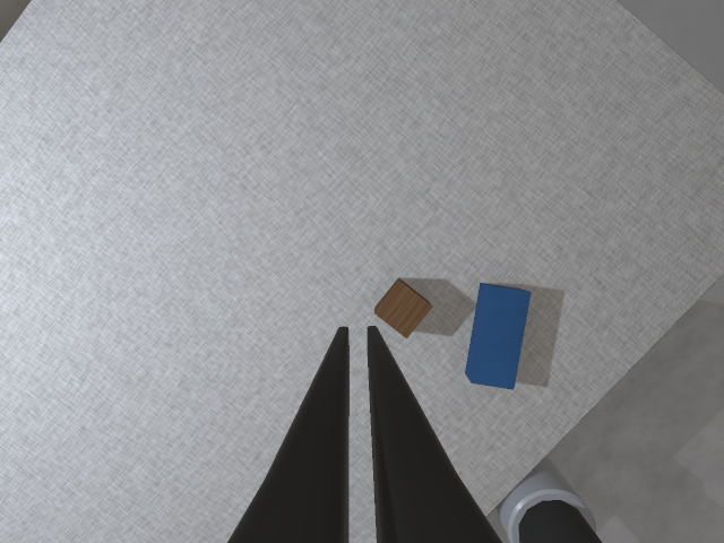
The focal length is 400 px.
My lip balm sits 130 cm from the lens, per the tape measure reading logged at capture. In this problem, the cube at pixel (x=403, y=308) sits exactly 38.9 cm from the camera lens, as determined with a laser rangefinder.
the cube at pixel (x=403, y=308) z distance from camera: 38.9 cm
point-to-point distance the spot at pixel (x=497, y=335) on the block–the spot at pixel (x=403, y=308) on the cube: 9.7 cm
